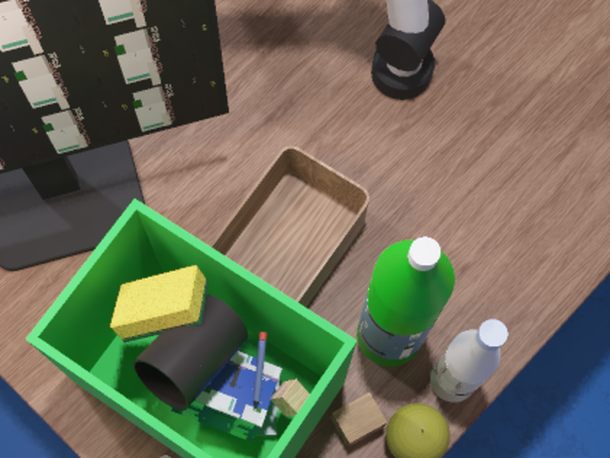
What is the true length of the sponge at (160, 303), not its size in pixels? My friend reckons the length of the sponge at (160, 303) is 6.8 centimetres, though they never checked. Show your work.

Distance from the camera ≈ 96.2 cm
Opposite edges: (113, 315), (207, 292)
Apparent span = √((207 − 113)² + (315 − 292)²) = 97 px
Focal length ≈ 850 px
True span = distance from the camera × apparent span ÷ focal length = 96.2 × 97 ÷ 850 = 11.0 cm
